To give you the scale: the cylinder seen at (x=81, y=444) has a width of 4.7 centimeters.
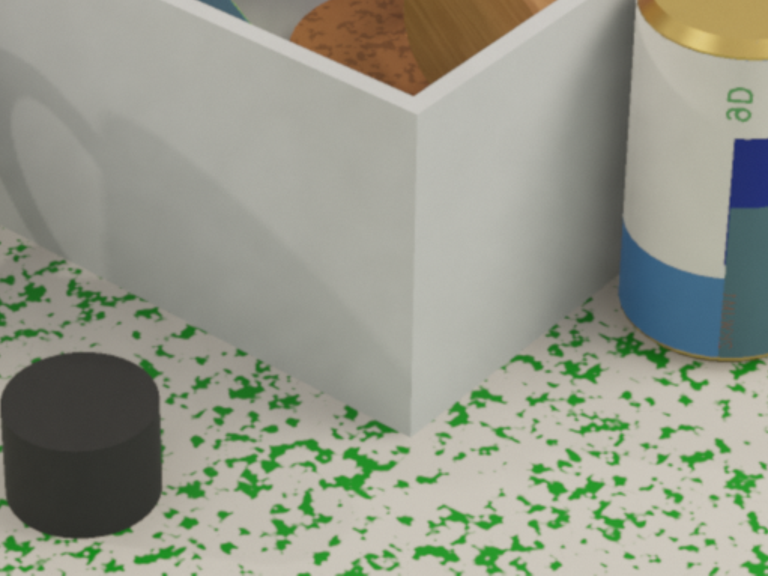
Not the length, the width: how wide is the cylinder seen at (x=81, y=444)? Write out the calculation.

Real size ≈ 4.7 cm (as stated)
So the width is 4.7 cm.
